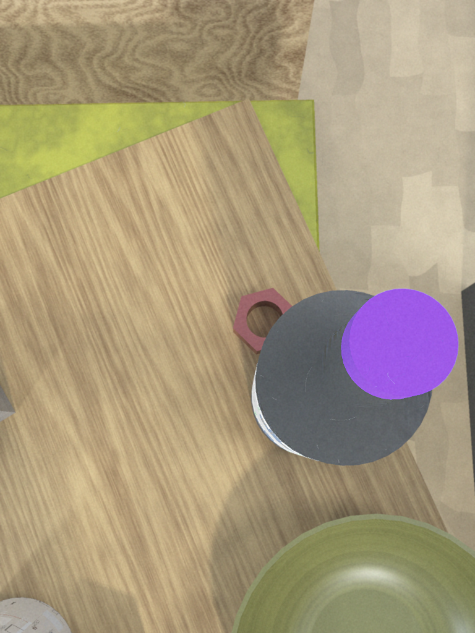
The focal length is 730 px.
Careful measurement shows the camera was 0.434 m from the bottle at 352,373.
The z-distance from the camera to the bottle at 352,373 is 0.434 m.
